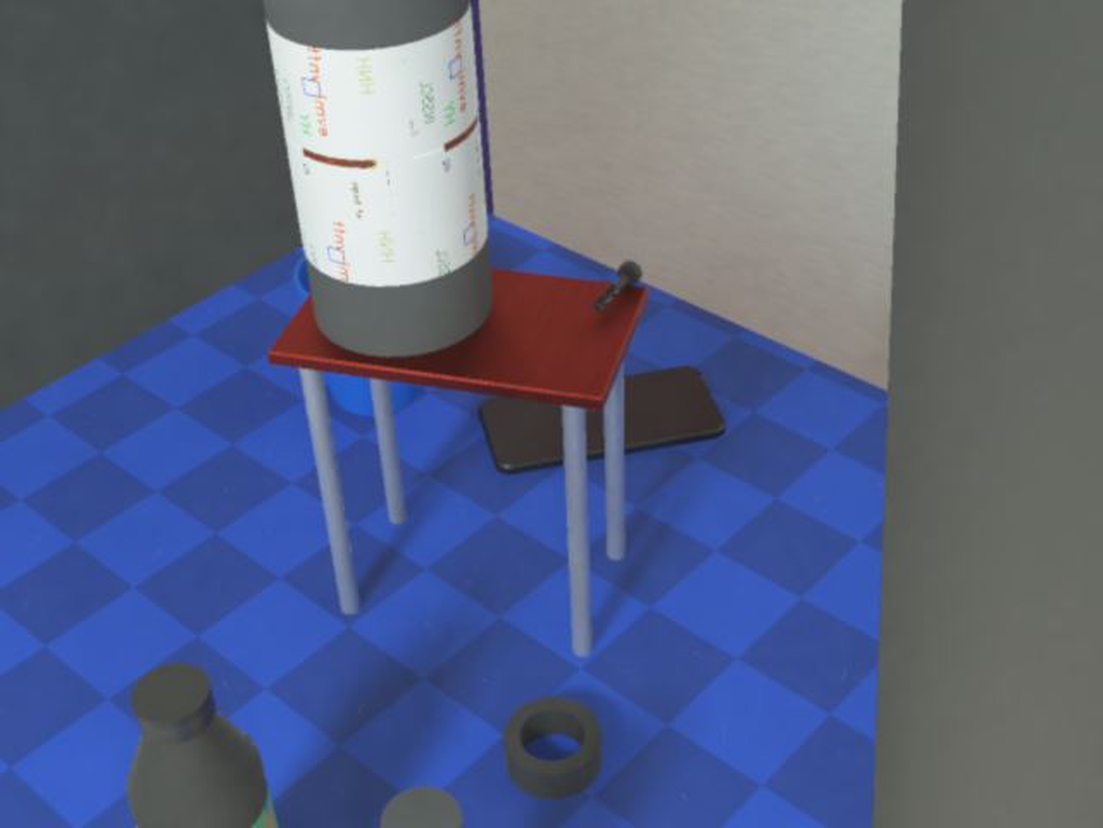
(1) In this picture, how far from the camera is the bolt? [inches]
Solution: 29.5in
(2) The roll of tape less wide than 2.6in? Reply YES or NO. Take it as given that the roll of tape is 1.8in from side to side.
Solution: YES
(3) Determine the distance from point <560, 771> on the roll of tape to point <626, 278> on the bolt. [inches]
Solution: 9.3in
